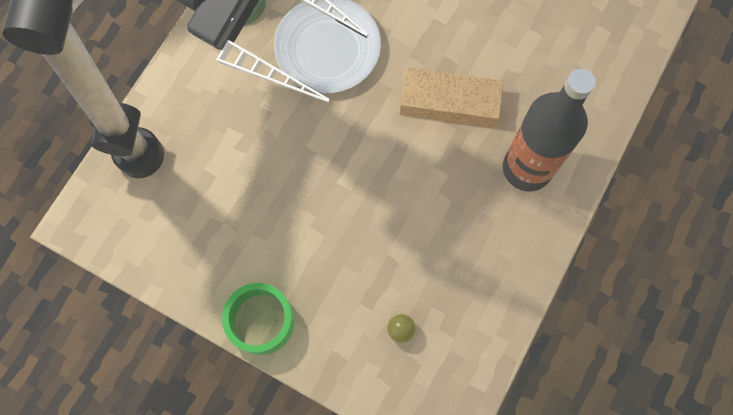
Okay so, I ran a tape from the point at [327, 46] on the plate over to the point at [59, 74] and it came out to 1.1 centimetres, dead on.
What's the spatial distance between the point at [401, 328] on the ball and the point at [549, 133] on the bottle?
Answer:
32.6 centimetres or so.
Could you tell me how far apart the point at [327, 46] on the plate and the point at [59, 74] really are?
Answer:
Roughly 46.4 centimetres. The 1.1 centimetres figure must have the wrong number or unit.
